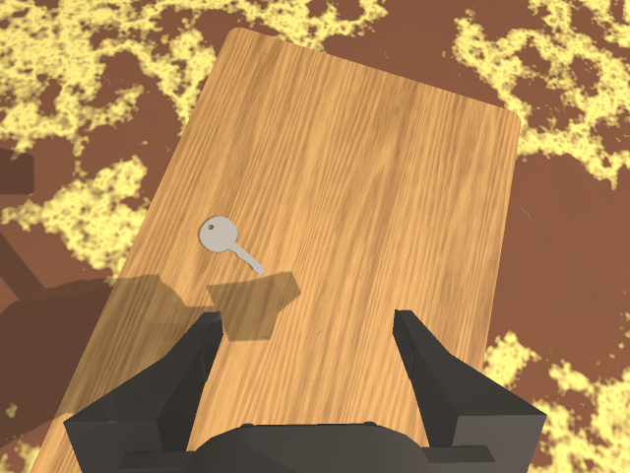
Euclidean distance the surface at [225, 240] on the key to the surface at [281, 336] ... 0.079 metres.
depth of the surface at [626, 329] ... 0.259 metres.
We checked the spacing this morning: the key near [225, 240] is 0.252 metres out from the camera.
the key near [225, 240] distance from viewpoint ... 0.252 metres.
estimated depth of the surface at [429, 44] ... 0.314 metres.
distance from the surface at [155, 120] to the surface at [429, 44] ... 0.25 metres.
